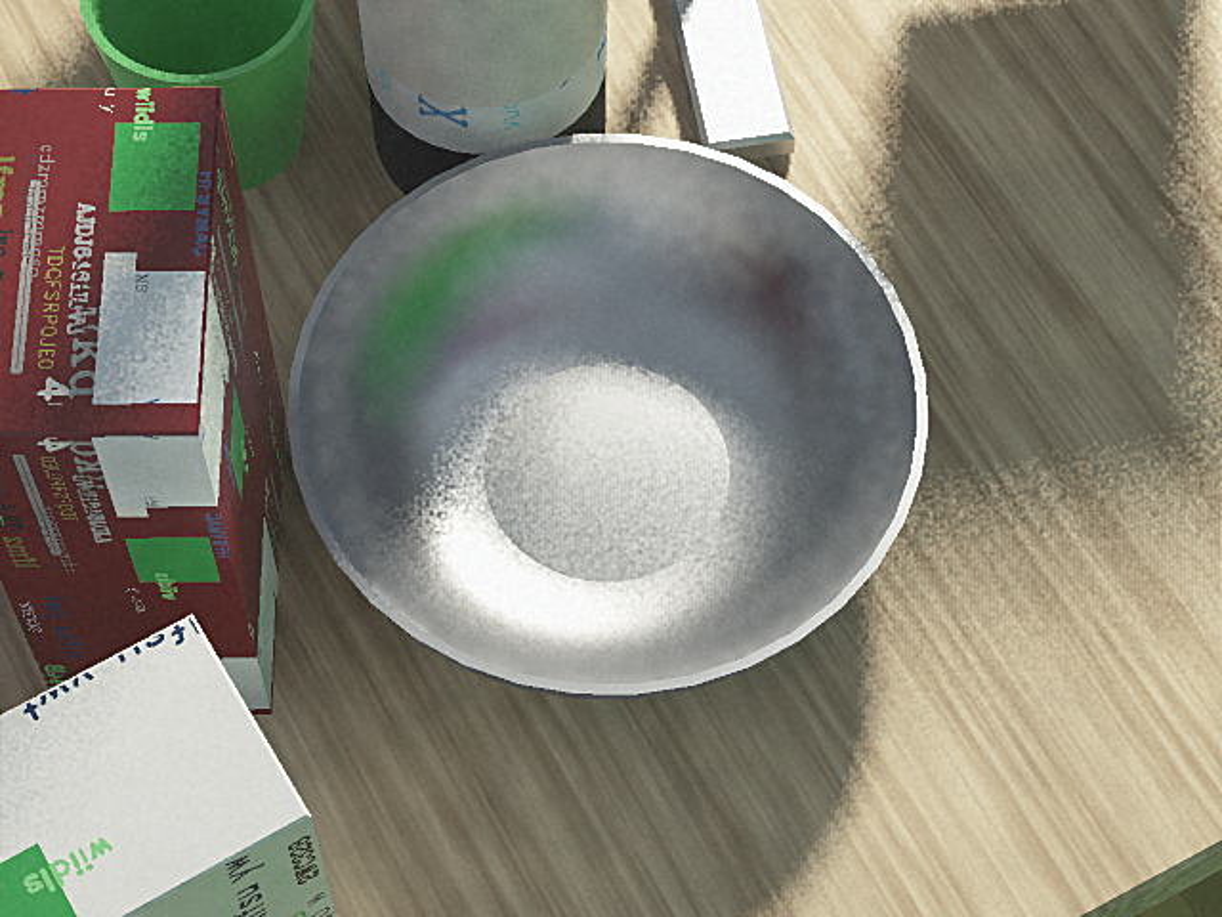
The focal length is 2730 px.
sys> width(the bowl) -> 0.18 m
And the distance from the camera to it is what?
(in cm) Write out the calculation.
Physical span ≈ 18.0 cm, as given
Edges: (287, 416), (927, 416)
Span in pixels = 927 − 287 = 640 px
Distance from the camera = focal length × physical span / span in pixels = 2730 × 18.0 / 640 = 76.8 cm
